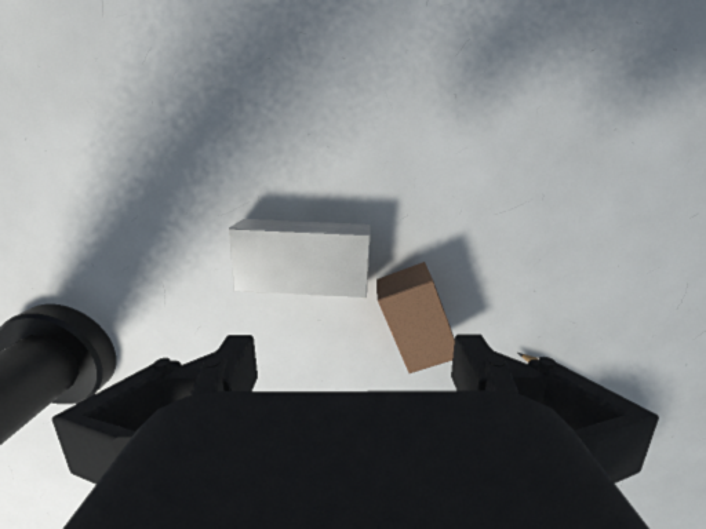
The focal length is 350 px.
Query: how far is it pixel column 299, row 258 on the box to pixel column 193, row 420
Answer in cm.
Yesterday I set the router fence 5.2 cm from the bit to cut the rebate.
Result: 18.1 cm.
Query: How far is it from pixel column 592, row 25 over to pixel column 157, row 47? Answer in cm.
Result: 27.2 cm.
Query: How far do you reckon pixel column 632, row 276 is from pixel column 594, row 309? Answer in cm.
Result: 3.5 cm.
